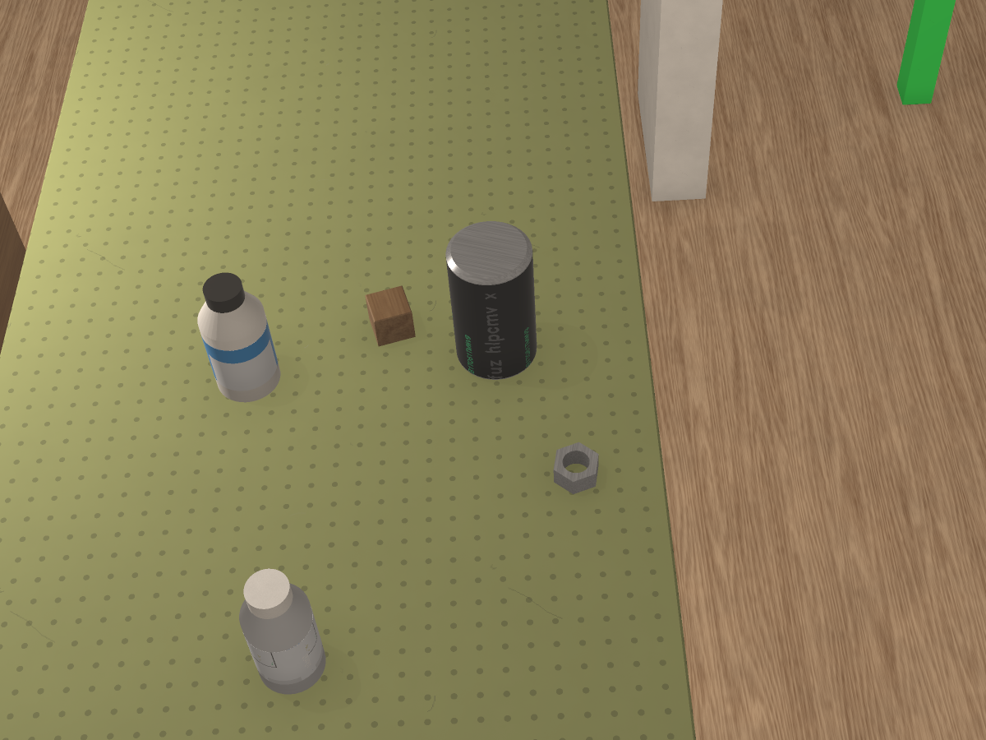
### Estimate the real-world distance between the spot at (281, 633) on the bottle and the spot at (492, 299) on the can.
Approx. 30 centimeters.

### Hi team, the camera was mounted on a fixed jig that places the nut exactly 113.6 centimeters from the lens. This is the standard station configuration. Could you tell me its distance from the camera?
113.6 centimeters.

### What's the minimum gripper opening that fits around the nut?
Approx. 3.4 centimeters.

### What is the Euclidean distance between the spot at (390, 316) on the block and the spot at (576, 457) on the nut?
Approx. 20.3 centimeters.

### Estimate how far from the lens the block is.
Approx. 120.7 centimeters.

